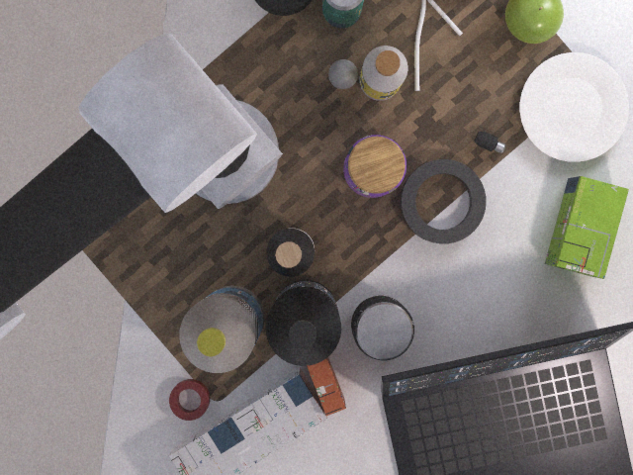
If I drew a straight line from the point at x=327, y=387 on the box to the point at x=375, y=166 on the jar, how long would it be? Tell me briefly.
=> About 292 mm.
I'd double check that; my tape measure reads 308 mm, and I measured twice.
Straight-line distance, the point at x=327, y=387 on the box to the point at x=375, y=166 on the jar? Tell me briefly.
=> 308 mm
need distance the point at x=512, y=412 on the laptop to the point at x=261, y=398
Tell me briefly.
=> 363 mm
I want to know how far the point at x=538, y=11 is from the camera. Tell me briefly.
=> That's 1501 mm.
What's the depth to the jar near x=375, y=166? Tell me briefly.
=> 1456 mm.
